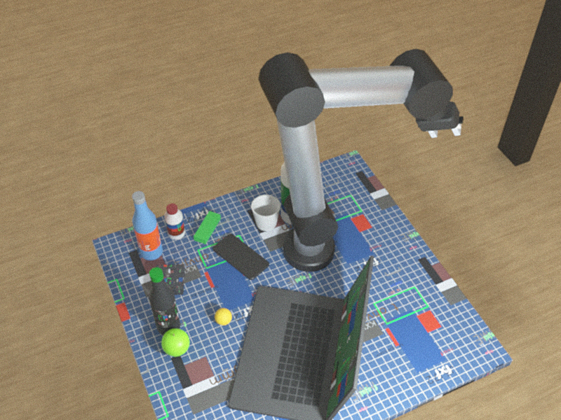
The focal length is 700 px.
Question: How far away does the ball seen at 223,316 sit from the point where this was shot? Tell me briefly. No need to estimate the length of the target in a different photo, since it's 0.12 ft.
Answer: It's about 6 ft away.

